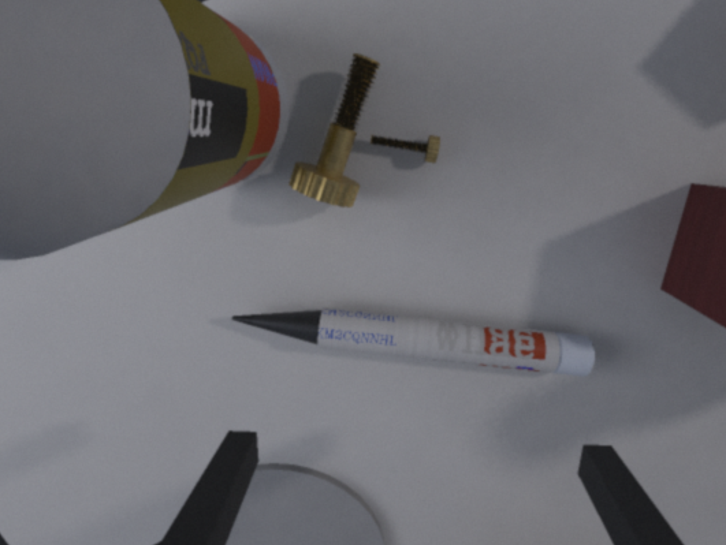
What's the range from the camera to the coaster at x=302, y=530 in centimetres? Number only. 21.9
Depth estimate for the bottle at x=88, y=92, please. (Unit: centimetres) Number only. 6.1
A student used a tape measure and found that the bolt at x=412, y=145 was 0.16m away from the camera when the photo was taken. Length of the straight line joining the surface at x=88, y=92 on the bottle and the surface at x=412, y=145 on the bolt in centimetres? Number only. 11.5
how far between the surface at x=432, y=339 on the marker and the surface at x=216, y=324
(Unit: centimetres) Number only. 9
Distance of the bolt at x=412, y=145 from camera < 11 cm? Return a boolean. false
